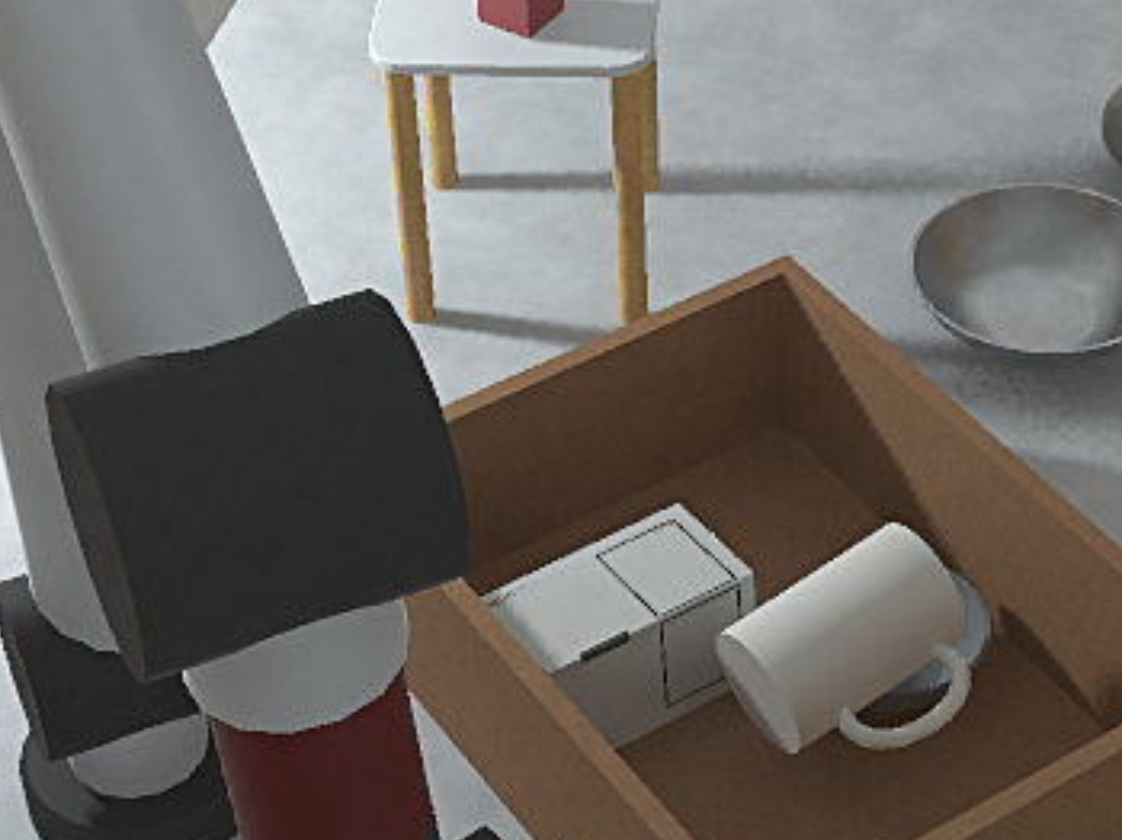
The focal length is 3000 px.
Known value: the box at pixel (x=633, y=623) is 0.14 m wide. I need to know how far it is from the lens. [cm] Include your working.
Physical size = 14.0 cm (from the question)
Endpoints: (550, 672), (750, 571)
Apparent size = √((750 - 550)² + (672 - 571)²) = 224 px
Depth = focal length · physical size / apparent size = 3000 · 14.0 / 224 = 187.5 cm
